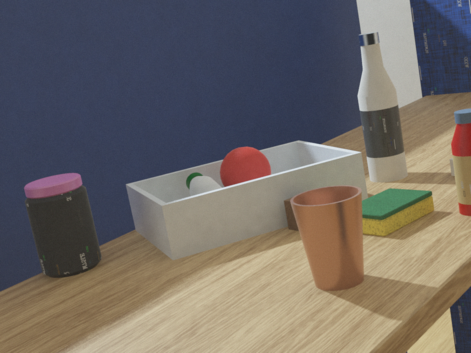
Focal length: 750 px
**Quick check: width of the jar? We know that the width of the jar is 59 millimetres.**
59 millimetres

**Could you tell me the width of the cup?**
46 millimetres

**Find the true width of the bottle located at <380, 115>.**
43 millimetres

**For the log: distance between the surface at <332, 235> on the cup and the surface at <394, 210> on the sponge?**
146 millimetres

